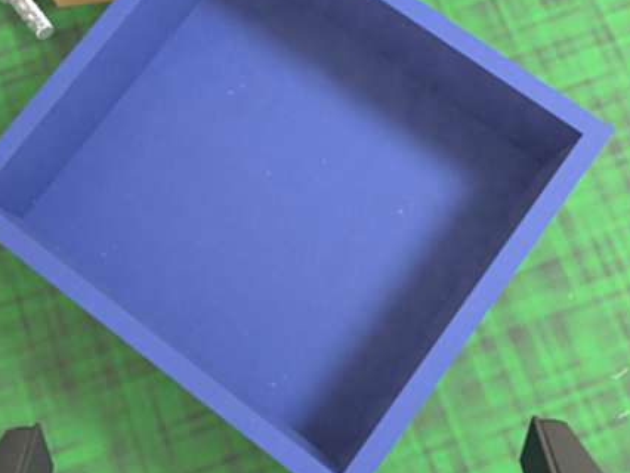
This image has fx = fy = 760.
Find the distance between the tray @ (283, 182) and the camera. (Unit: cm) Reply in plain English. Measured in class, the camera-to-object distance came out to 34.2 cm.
From what you told me, 34.2 cm.
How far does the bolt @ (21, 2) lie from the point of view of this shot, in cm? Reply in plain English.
It's 34.5 cm away.
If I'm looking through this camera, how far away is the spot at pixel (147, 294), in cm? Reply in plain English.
That's 33.2 cm.
